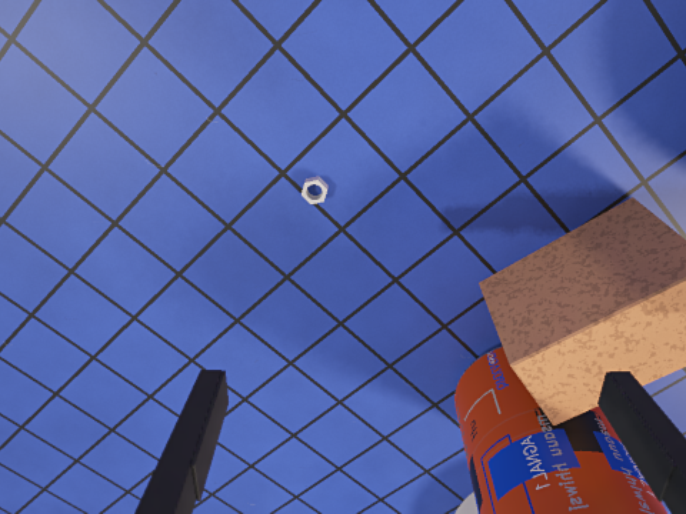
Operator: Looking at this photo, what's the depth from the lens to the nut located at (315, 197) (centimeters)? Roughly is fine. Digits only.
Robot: 22
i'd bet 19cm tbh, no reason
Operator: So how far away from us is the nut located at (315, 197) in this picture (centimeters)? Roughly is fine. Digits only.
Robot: 22
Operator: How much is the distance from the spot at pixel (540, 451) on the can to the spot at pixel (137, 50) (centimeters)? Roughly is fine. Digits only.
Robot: 21
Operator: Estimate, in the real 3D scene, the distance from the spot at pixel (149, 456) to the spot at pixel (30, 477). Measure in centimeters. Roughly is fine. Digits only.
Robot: 7
